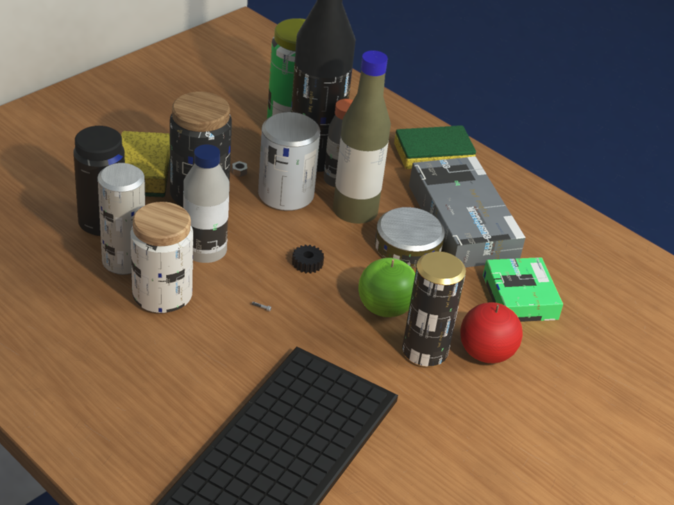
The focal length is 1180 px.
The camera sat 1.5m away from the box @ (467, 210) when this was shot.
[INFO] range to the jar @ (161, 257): 1.3m
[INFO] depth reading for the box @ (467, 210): 1.5m
